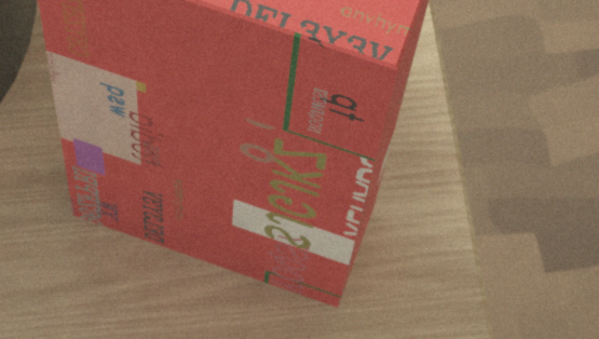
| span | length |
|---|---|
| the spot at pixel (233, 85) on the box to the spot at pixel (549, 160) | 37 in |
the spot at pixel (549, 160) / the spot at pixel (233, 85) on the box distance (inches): 37
